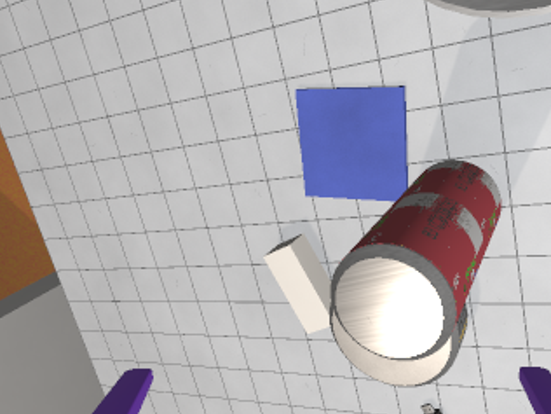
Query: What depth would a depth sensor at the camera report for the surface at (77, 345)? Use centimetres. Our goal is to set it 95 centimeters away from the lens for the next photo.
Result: 147.8 cm.
